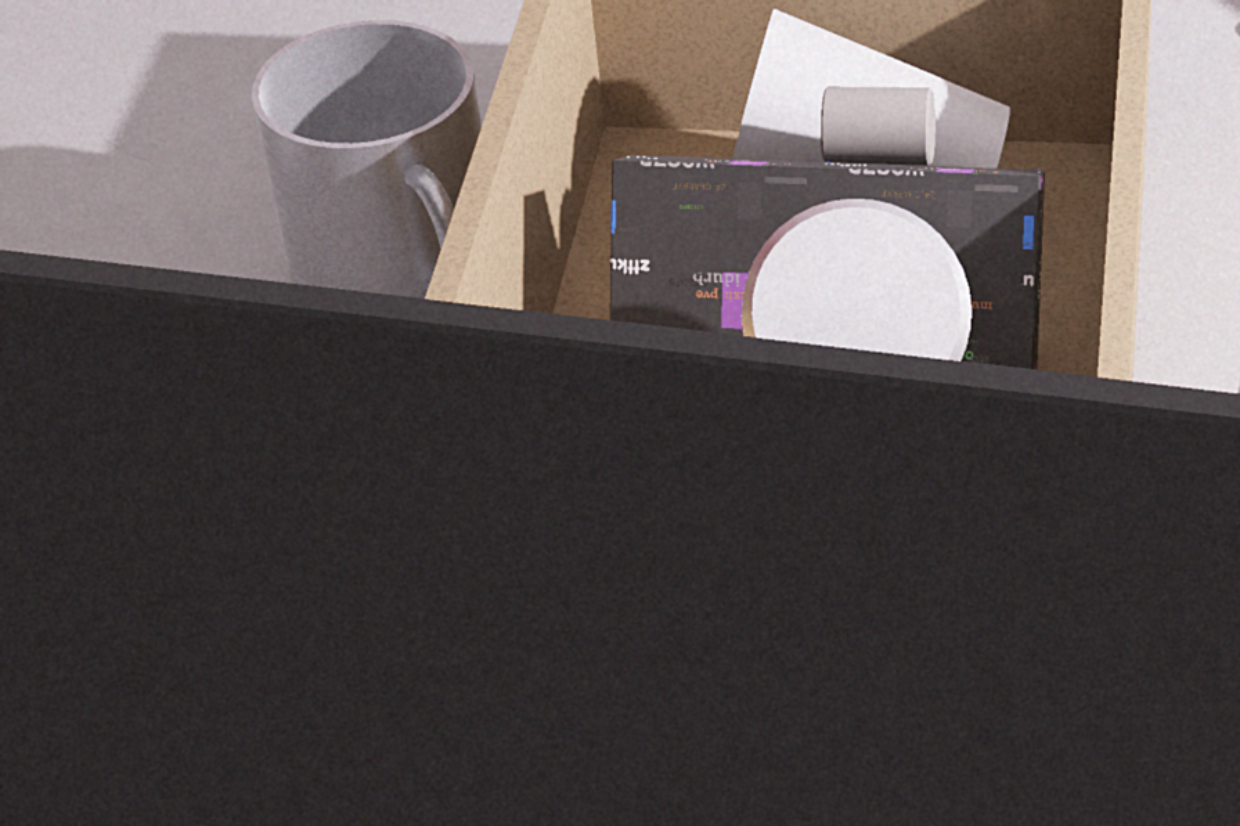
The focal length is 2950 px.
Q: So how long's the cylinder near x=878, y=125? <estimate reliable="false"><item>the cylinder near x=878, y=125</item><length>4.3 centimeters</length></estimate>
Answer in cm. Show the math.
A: Depth ≈ 119.0 cm
Endpoints: (820, 124), (934, 126)
Apparent span = √((934 − 820)² + (126 − 124)²) = 114 px
Physical span = depth × apparent span / focal length = 119.0 × 114 / 2950 = 4.6 cm
